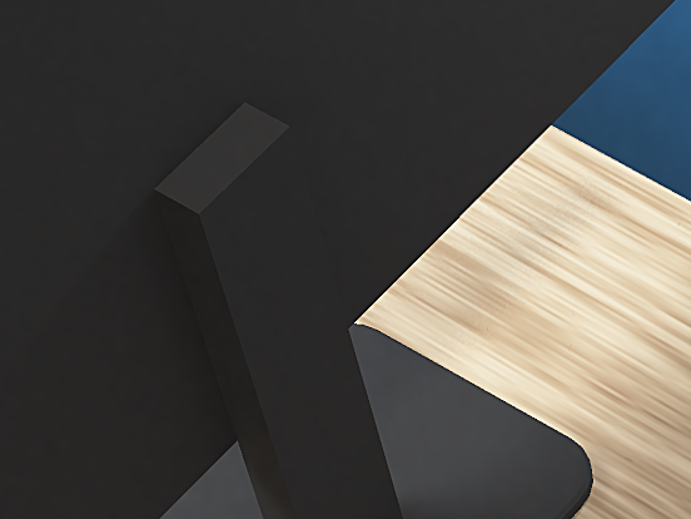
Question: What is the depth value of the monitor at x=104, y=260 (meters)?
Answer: The monitor at x=104, y=260 sits 1.6 meters from the camera.

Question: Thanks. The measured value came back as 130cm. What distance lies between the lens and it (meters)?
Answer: The distance between the lens and the monitor at x=104, y=260 is 1.3 meters.

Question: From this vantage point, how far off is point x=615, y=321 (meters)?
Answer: The scene depth at point x=615, y=321 is 1.53 meters.

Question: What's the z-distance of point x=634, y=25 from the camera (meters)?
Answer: The distance between the lens and point x=634, y=25 is 1.49 meters.

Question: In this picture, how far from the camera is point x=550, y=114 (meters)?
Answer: Relative to the camera, point x=550, y=114 sits at a depth of 1.47 meters.

